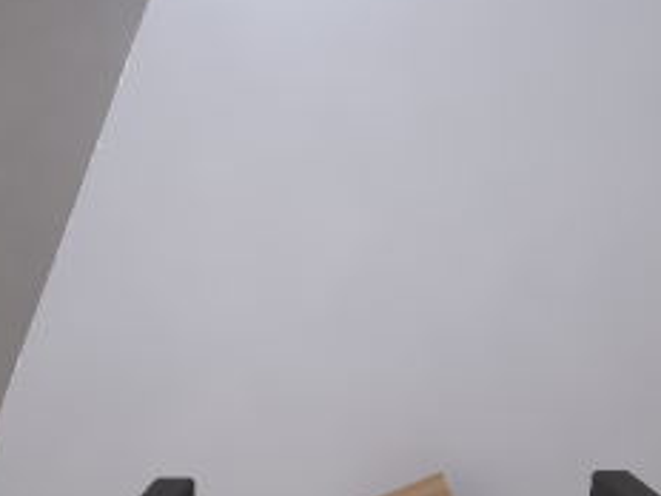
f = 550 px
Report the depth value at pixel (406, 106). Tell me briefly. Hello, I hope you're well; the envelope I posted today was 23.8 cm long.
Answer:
Its depth is about 26.1 cm.
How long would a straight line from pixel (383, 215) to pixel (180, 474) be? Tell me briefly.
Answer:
15.9 cm
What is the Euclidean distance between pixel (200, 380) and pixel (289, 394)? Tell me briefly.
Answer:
4.3 cm
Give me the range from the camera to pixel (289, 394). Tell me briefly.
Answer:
I'd estimate 25.7 cm.
